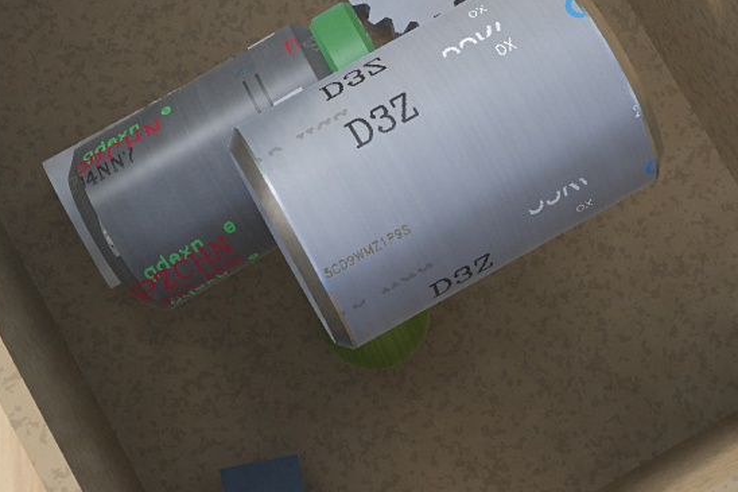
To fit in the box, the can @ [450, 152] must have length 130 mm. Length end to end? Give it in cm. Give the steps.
Distance ≈ 56.4 cm
Opposite edges: (279, 246), (625, 54)
Span in the image = √((625 − 279)² + (246 − 54)²) = 396 px
Focal length ≈ 2010 px
True span = distance × span in the image ÷ focal length = 56.4 × 396 ÷ 2010 = 11.1 cm
